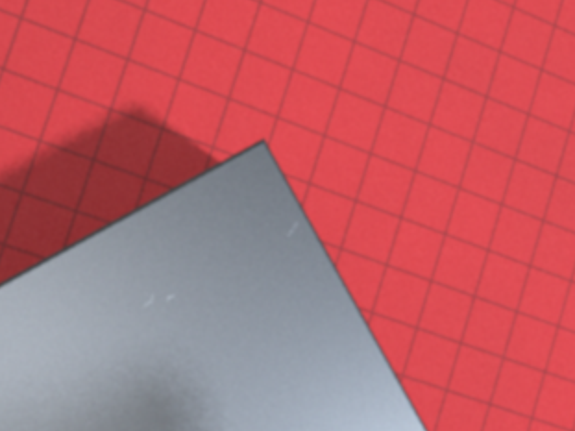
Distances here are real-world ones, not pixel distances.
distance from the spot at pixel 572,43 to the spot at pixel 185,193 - 114 millimetres
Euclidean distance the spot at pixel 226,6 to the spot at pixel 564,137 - 84 millimetres
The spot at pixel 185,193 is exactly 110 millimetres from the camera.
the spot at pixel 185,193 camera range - 110 millimetres
